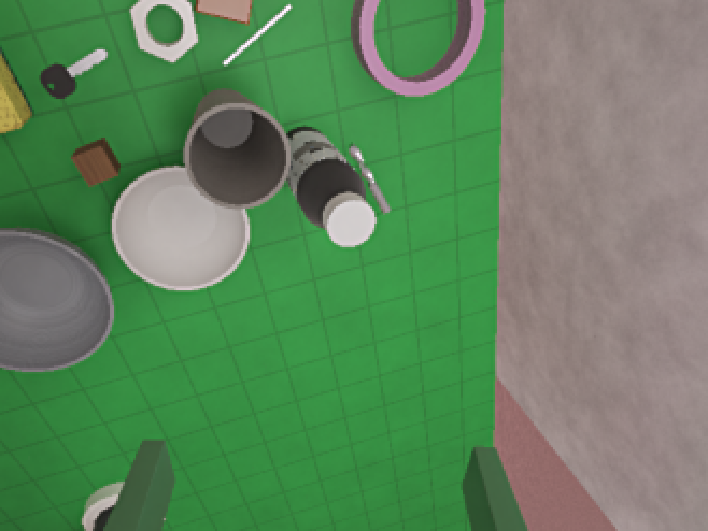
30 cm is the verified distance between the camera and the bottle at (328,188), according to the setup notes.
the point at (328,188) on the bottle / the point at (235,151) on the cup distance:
10.6 cm
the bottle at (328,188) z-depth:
30 cm
